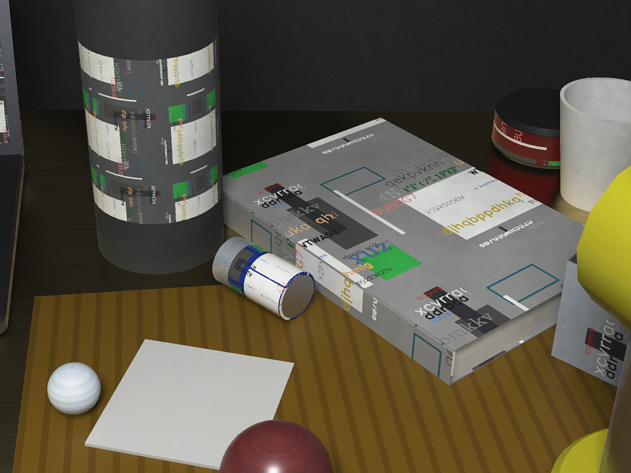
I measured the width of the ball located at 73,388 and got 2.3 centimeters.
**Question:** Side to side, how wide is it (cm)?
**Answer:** 2.3 centimeters

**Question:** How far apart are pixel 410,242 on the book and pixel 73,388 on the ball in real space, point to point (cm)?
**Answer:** 20.1 centimeters

